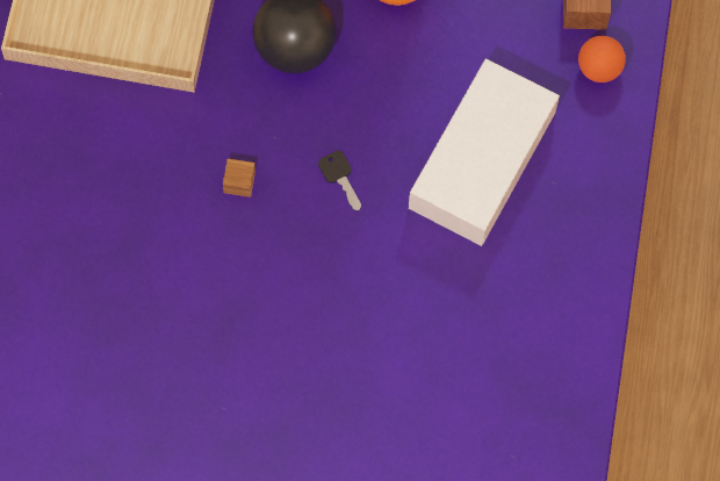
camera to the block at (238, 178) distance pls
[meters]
2.11
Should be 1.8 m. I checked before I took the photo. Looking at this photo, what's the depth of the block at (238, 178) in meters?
1.8
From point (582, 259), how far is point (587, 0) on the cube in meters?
0.19
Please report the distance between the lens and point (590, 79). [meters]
1.84
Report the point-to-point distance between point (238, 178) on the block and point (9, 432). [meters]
0.24
